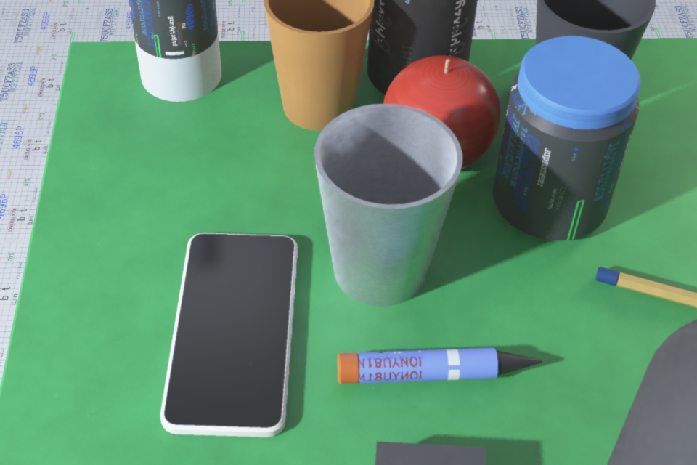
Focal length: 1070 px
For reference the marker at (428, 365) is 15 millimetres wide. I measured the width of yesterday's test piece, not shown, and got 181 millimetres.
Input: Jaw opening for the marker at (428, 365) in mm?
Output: 15 mm
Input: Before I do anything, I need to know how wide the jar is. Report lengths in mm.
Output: ~64 mm
